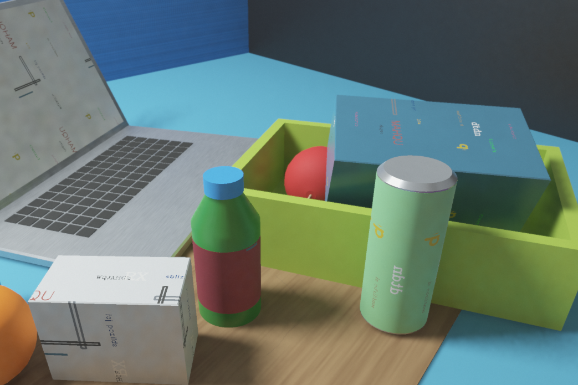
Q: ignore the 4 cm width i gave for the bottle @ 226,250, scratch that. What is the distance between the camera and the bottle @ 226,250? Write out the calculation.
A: Actual size ≈ 5.1 cm
Edge pixels: (192, 247), (260, 246)
Size in pixels = √((260 − 192)² + (247 − 246)²) = 68 px
Focal length ≈ 500 px
Distance from the camera = focal length × actual size ÷ size in pixels = 500 × 5.1 ÷ 68 = 37.5 cm
